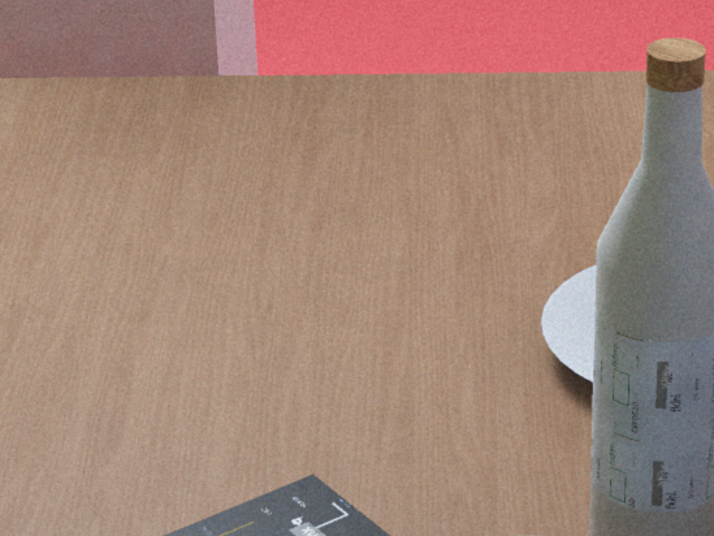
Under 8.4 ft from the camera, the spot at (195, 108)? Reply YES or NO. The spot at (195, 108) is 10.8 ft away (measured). NO.
